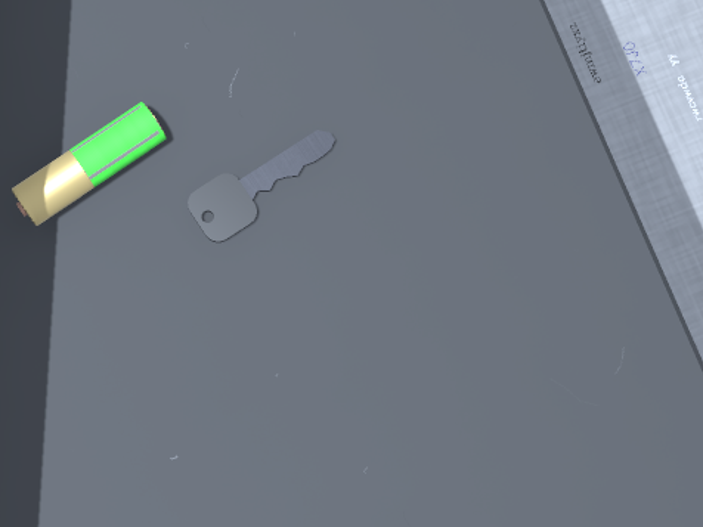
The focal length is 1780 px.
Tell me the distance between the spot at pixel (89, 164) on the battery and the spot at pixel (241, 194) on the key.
4.9 centimeters

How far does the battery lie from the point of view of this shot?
55.9 centimeters

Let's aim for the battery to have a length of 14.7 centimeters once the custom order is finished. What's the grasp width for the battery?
1.3 centimeters

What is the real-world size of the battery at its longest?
5 centimeters

